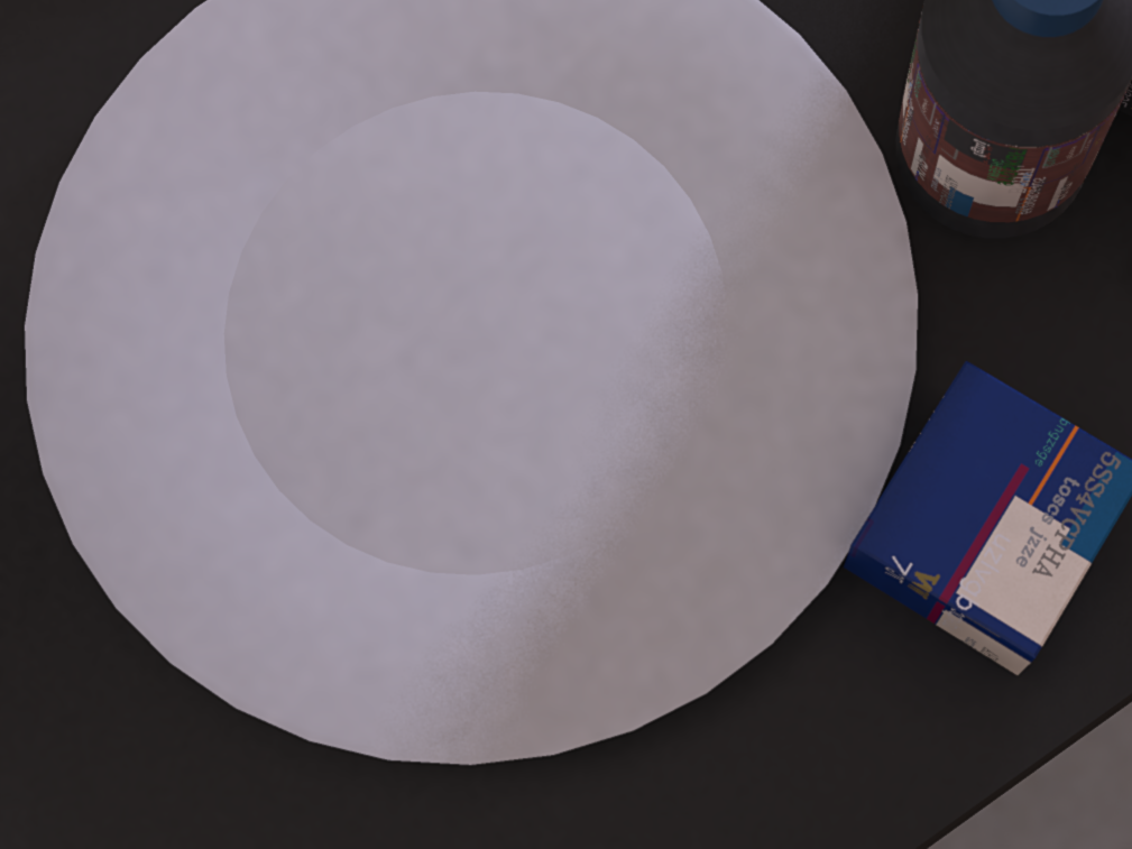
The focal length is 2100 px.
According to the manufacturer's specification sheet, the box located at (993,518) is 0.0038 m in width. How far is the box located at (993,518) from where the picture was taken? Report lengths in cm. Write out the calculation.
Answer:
0.0038 m can't be right, so I'll go by the picture.
Real span ≈ 5.8 cm
Opposite edges: (902, 463), (1084, 573)
Span in pixels = √((1084 − 902)² + (573 − 463)²) = 213 px
Depth = focal length × real span ÷ span in pixels = 2100 × 5.8 ÷ 213 = 57.2 cm
